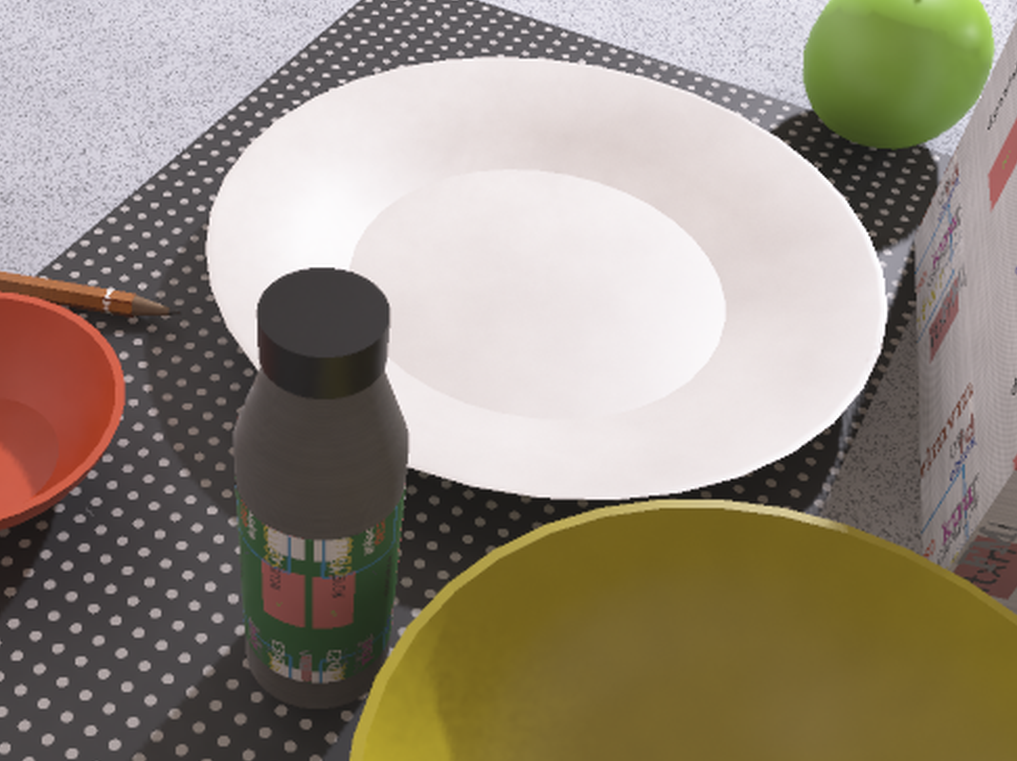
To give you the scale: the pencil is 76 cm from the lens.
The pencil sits 76 cm from the camera.
